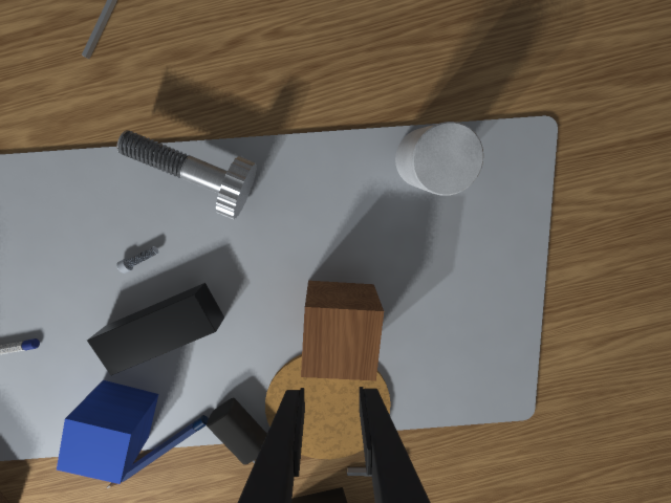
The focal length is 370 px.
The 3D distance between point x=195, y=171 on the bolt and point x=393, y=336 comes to 18.2 cm.
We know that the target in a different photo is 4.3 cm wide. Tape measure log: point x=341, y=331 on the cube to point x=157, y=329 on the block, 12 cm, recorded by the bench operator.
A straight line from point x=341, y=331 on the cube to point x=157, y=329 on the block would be 12 cm long.
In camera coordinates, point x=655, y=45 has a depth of 22.6 cm.
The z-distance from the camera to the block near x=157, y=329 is 23.9 cm.
